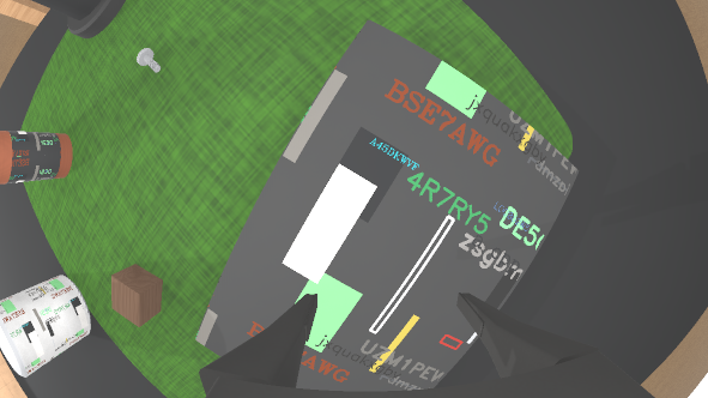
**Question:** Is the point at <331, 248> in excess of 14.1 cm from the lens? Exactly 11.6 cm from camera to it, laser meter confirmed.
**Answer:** nope

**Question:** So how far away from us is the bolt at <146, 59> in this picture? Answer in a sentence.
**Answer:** The distance from the camera to the bolt at <146, 59> is 12.1 cm.

